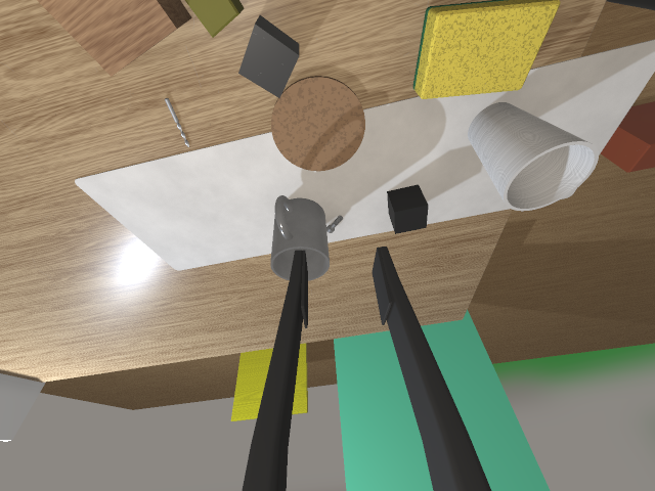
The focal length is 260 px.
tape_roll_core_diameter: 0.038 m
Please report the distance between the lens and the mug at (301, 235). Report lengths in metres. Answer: 0.315 m.
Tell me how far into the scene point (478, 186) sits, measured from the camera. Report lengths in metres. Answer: 0.368 m.
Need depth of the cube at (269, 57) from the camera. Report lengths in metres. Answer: 0.207 m.
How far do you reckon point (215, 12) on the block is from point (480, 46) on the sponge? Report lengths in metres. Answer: 0.213 m.
